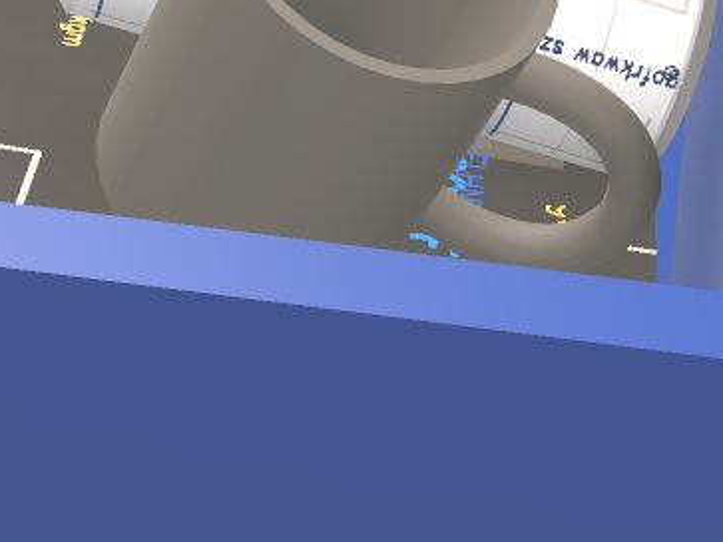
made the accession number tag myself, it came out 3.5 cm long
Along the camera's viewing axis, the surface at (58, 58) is 60.8 cm out.
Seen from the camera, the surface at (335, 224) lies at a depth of 50.4 cm.
